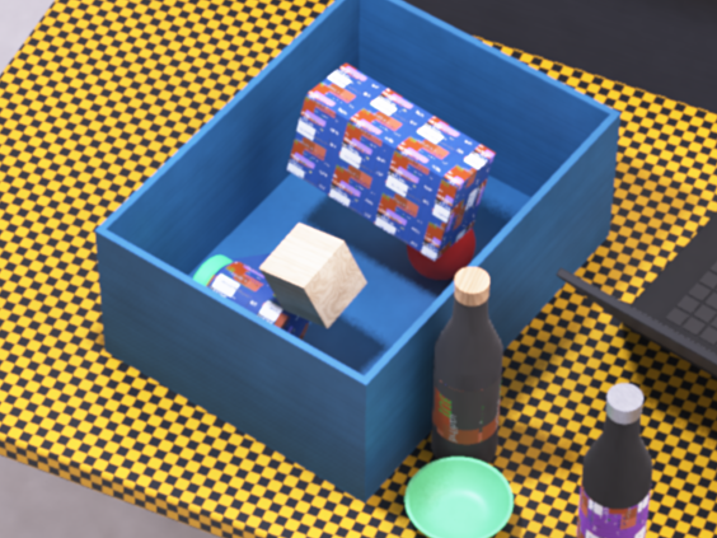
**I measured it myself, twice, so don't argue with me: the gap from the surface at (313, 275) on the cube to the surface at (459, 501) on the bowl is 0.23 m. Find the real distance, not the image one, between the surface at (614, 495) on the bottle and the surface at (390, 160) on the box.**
0.38 m

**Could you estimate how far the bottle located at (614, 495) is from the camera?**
2.7 m

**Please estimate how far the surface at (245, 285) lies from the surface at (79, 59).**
0.39 m

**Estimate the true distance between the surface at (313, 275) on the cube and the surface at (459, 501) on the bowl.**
0.23 m

